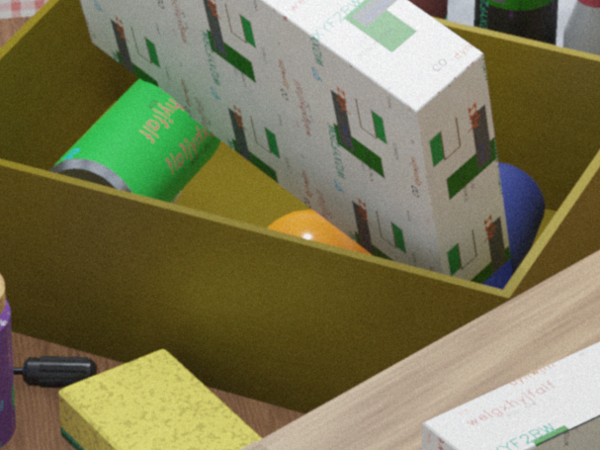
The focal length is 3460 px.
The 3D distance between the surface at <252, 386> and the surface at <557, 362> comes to 0.5 m.
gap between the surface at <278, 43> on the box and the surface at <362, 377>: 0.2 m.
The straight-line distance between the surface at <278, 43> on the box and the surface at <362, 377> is 0.2 m.
